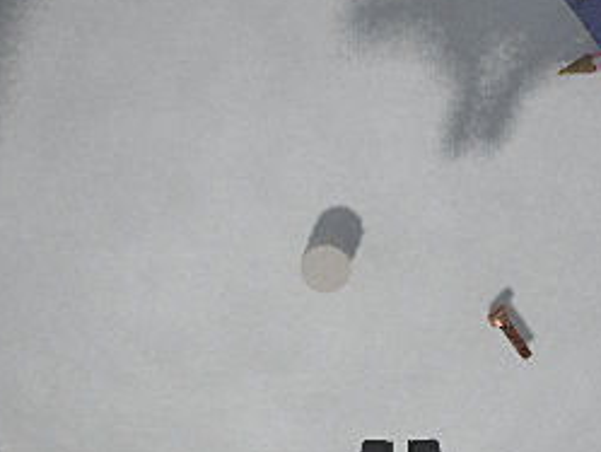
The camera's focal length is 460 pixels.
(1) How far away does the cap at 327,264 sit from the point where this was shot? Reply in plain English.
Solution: The camera is 19.1 centimetres from the cap at 327,264.
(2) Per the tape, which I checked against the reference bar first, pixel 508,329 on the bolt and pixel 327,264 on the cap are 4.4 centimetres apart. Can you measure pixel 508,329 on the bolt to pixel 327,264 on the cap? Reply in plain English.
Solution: Using the given value, 4.4 centimetres.
